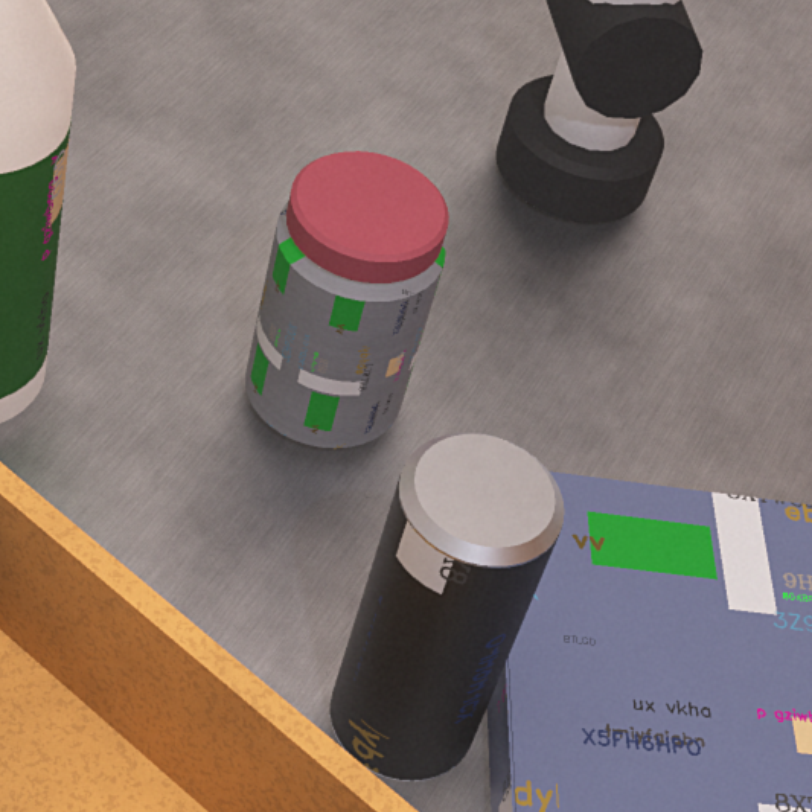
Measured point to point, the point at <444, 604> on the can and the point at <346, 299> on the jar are 14.9 cm apart.
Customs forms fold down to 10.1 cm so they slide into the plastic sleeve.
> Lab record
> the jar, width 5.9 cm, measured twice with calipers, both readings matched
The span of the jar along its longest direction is 11.3 cm.
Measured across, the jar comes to 5.9 cm.
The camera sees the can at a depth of 56.2 cm.
